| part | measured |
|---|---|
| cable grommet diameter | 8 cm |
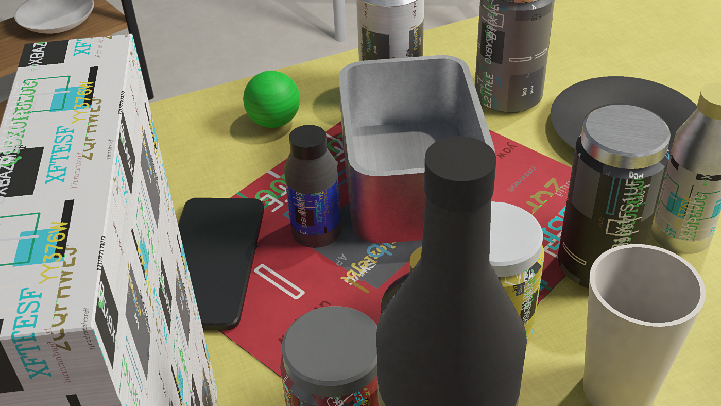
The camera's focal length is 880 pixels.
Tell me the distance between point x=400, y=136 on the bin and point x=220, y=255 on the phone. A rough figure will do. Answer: 23 cm
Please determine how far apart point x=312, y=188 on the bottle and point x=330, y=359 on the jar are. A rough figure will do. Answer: 21 cm
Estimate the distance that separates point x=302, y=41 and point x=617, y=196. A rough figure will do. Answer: 162 cm
